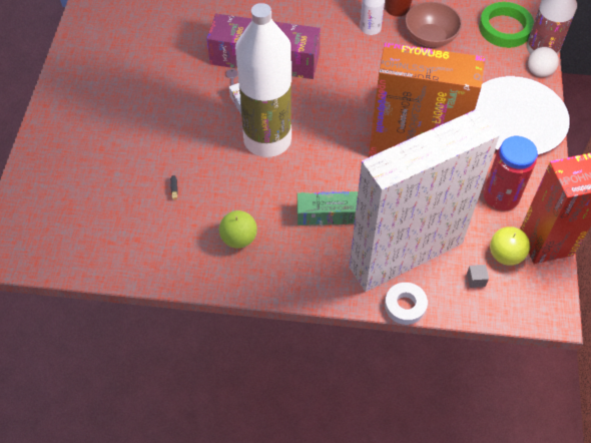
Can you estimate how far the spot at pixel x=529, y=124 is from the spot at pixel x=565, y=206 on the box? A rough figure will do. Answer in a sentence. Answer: From the spot at pixel x=565, y=206 on the box to the spot at pixel x=529, y=124 it is 34 cm.
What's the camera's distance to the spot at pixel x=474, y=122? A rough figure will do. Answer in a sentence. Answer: The spot at pixel x=474, y=122 has a depth from the camera of 112 cm.
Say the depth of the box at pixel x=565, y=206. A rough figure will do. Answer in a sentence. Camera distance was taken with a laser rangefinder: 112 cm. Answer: The camera sees the box at pixel x=565, y=206 at a depth of 112 cm.
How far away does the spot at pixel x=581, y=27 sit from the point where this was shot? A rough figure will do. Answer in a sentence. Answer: Measured from the camera, the spot at pixel x=581, y=27 is 245 cm away.
